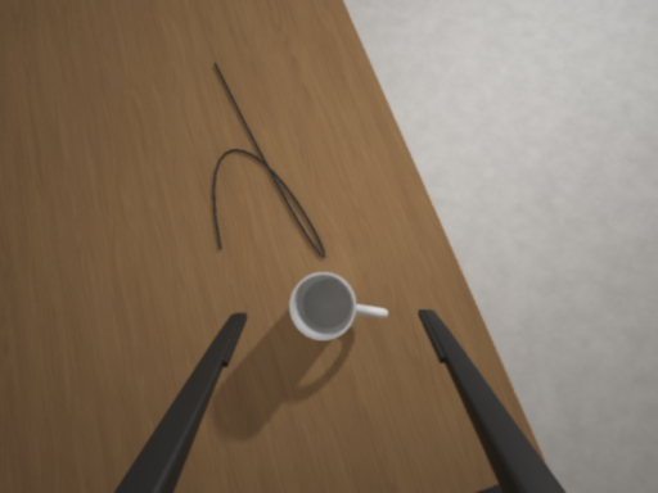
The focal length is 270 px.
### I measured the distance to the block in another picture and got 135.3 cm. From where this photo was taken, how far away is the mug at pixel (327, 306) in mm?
~342 mm

